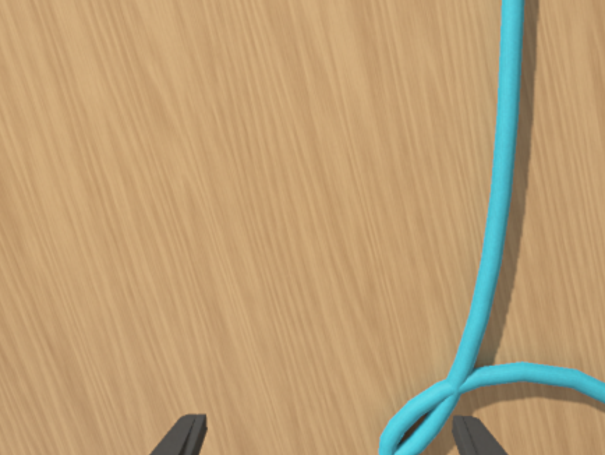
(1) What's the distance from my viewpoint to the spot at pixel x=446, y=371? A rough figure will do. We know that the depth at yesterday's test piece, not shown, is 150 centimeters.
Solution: About 19 centimeters.
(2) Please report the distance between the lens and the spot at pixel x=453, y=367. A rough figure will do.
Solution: About 18 centimeters.
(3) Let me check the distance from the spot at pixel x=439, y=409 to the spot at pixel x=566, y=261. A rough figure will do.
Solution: About 7 centimeters.
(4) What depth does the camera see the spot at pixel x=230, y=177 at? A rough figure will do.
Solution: About 18 centimeters.
